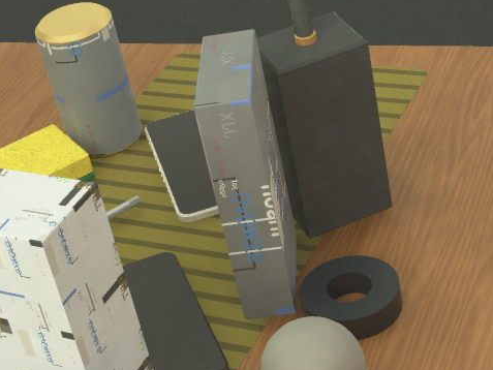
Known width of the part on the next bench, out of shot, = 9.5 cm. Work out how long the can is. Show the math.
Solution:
Depth ~ 113.9 cm
Edge pixels: (67, 5), (113, 154)
Apparent span = sqrt((113 - 67)**2 + (154 - 5)**2) = 156 px
Focal length ~ 1330 px
True span = depth * apparent span / focal length = 113.9 * 156 / 1330 = 13.4 cm
